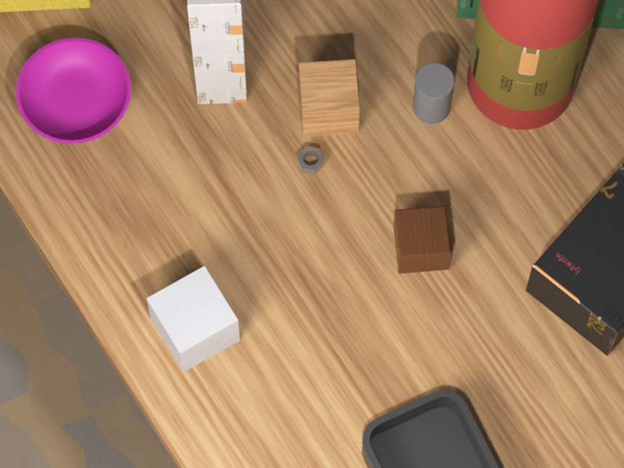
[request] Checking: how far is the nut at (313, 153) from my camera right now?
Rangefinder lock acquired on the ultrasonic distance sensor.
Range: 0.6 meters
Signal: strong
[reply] 1.9 meters.
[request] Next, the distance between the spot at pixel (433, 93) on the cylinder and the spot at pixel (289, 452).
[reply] Estimated: 0.3 meters.
